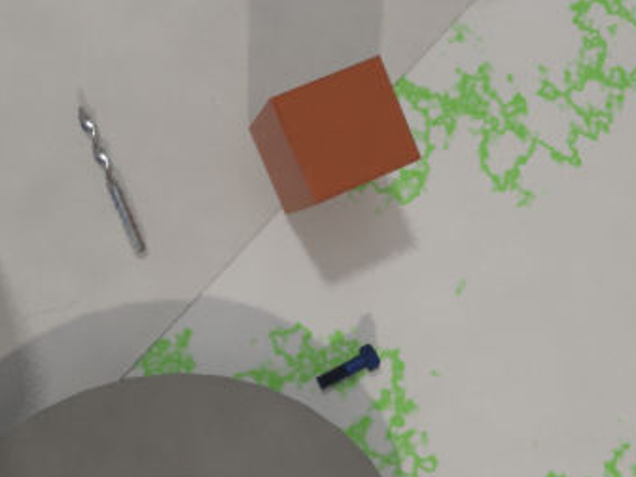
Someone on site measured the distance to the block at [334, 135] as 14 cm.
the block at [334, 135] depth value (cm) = 14
